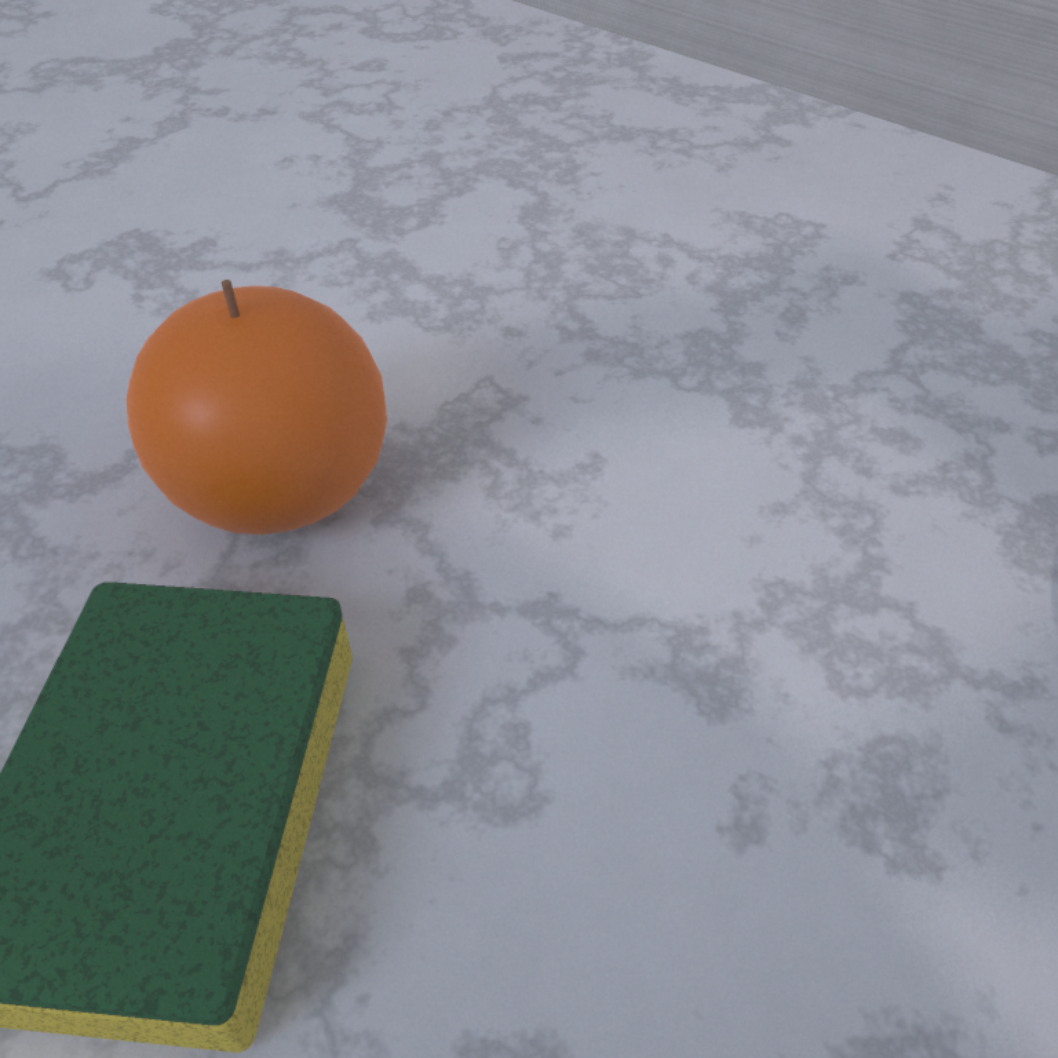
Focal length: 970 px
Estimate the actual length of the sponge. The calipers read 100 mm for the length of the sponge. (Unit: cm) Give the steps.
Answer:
Real span = 10.0 cm (from the question)
No estimate is needed, so the answer is 10.0 cm.
